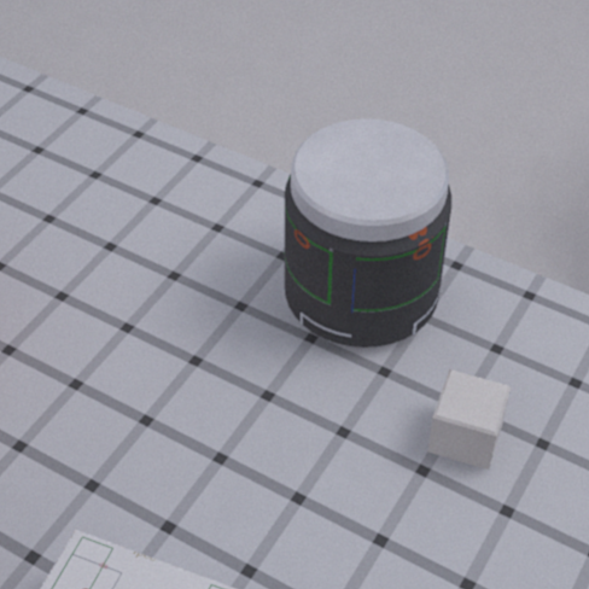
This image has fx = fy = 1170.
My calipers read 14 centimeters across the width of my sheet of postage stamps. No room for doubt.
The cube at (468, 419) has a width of 3.2 centimeters.
